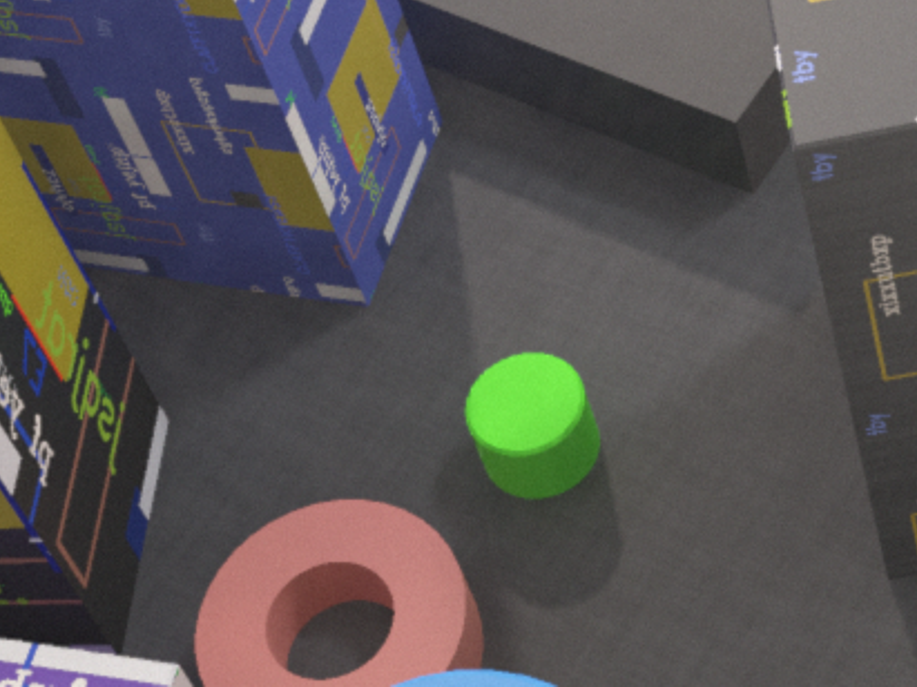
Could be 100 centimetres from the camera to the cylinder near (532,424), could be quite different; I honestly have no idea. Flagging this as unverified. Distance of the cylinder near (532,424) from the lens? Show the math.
True span ~ 2.9 cm
Endpoints: (477, 444), (589, 407)
Span in the image = sqrt((589 - 477)**2 + (444 - 407)**2) = 118 px
Focal length ~ 2880 px
Distance from the camera = focal length * true span / span in the image = 2880 * 2.9 / 118 = 70.8 cm
